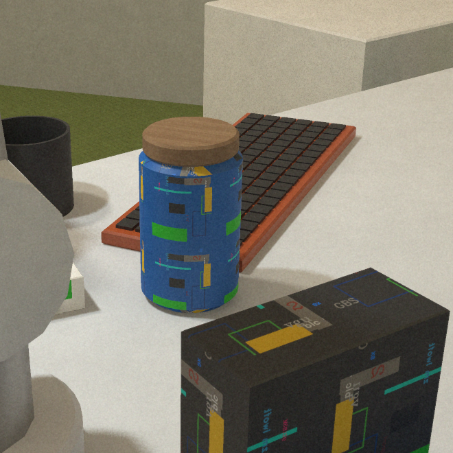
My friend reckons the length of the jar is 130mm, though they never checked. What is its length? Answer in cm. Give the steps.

Distance: about 66.2 cm
Endpoints: (190, 117), (190, 312)
Size in the image = 312 - 117 = 195 px
Focal length: about 890 px
Actual size = distance * size in the image / focal length = 66.2 * 195 / 890 = 14.5 cm
